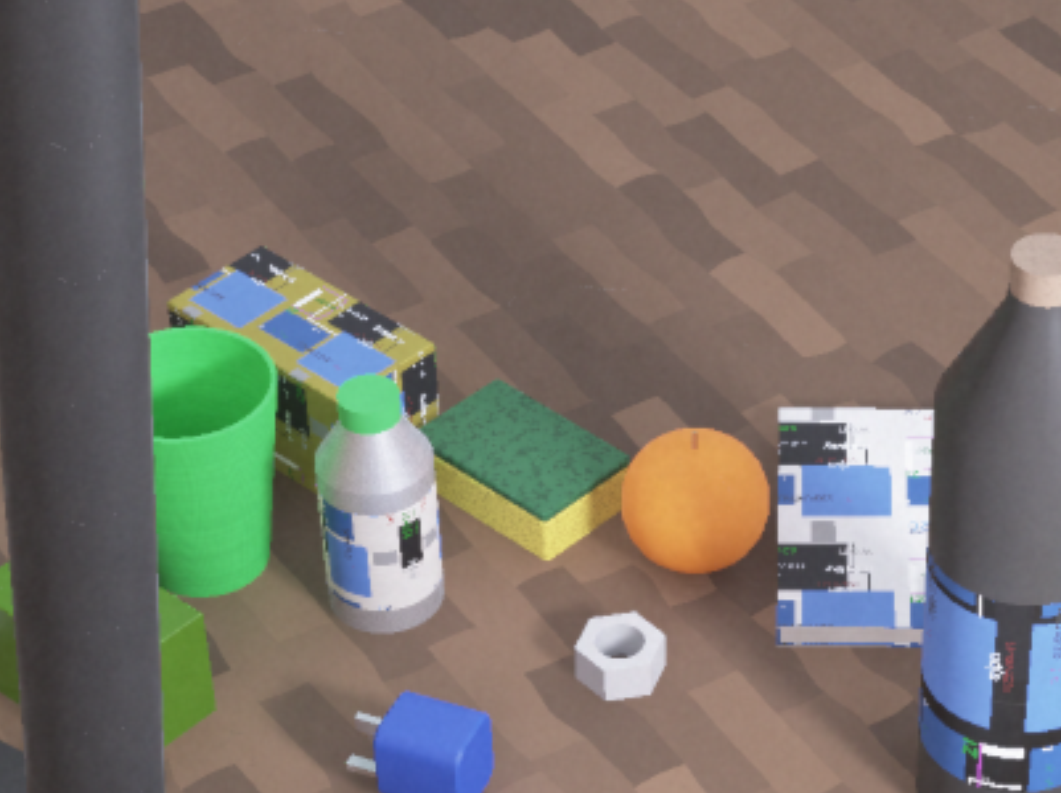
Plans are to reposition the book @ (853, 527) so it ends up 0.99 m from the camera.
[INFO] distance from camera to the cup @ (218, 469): 1.63 m
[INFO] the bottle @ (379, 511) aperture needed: 0.05 m
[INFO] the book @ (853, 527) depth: 1.72 m
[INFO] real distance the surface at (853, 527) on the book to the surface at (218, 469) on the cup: 0.32 m
